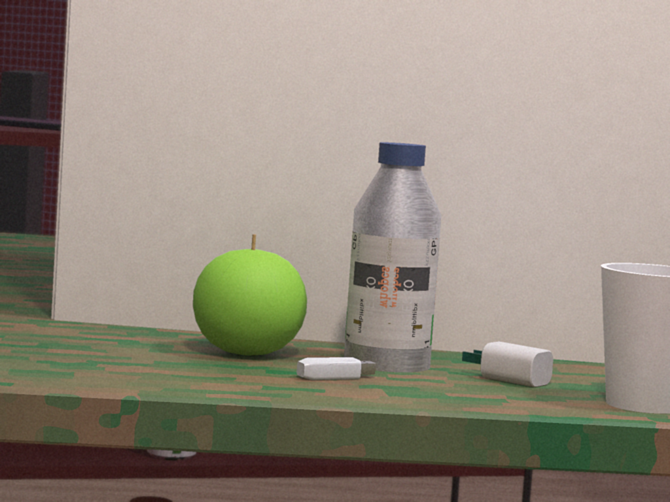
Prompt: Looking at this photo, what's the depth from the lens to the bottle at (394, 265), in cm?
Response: 111.9

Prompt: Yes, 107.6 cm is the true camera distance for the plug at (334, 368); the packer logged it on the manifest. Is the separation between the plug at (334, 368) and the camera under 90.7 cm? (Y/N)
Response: N

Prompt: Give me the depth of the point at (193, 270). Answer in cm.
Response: 123.1

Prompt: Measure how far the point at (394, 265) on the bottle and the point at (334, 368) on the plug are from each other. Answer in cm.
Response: 8.3

